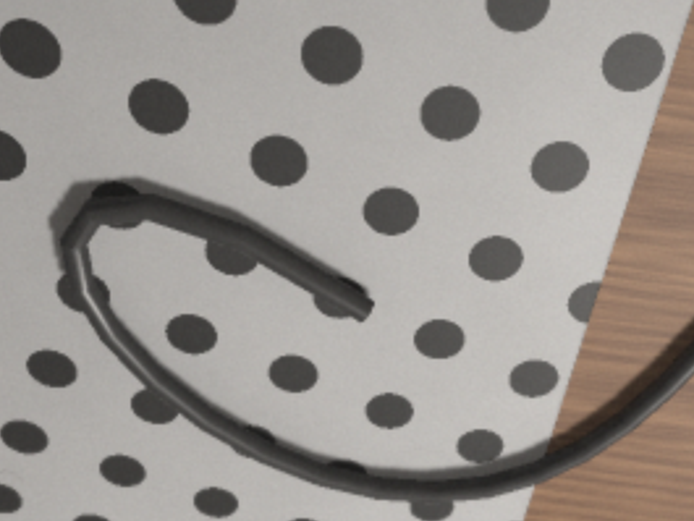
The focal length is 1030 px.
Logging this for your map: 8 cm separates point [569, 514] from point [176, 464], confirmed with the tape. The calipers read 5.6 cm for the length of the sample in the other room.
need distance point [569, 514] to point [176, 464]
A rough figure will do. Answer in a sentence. Point [569, 514] and point [176, 464] are 8 cm apart.
